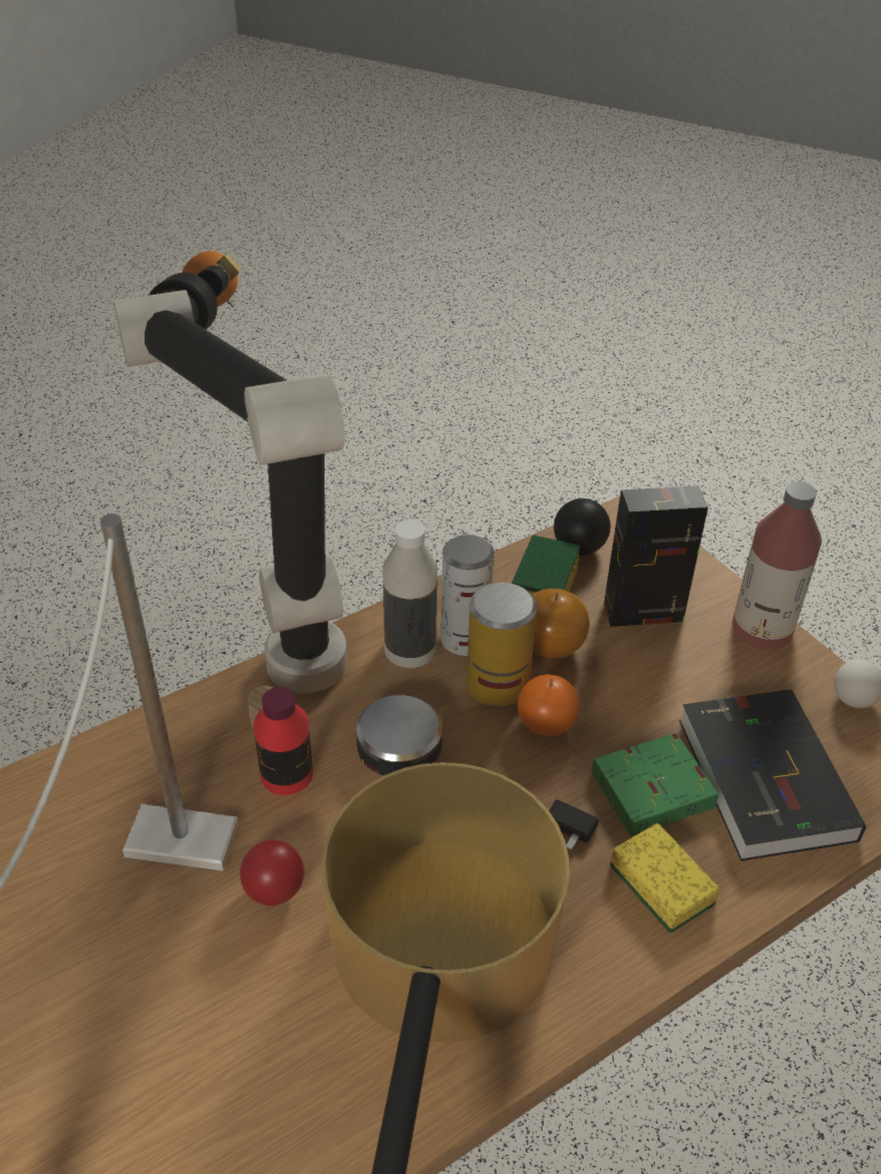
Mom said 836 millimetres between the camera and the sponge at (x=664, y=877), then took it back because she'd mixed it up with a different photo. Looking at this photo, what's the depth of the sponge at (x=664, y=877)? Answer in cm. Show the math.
Real size: about 5.9 cm
Endpoints: (640, 898), (688, 855)
Apparent size = sqrt((688 - 640)^2 + (898 - 855)^2) = 64 px
Focal length: about 1200 px
Distance from the camera = focal length * real size / apparent size = 1200 * 5.9 / 64 = 110.6 cm
